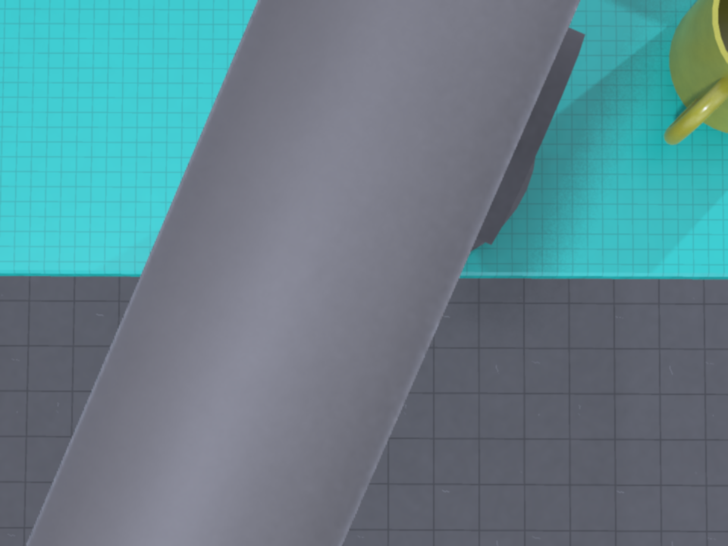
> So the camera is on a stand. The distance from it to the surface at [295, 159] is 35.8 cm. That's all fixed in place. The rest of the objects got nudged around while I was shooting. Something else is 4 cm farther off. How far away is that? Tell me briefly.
It works out to 39.8 cm.
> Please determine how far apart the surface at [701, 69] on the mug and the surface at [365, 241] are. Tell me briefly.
46.9 cm
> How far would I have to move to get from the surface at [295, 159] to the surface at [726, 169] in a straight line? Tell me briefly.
It comes to 53.4 cm.
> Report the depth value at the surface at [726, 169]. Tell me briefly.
It's 83.7 cm away.
